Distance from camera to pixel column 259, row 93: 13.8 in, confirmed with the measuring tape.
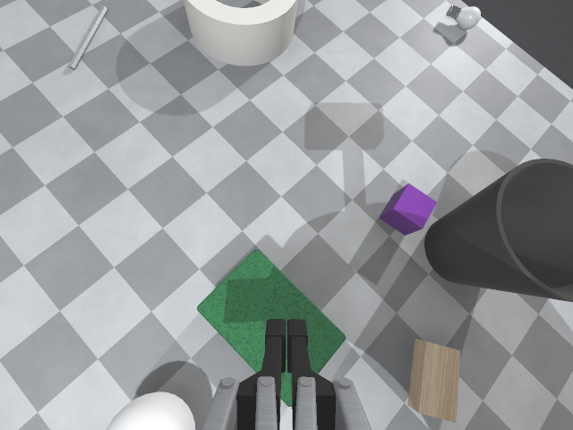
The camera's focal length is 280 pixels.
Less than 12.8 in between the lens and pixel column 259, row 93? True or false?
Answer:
false
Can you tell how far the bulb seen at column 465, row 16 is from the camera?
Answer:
15.7 in
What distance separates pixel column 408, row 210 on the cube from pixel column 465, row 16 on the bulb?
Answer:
12.7 in
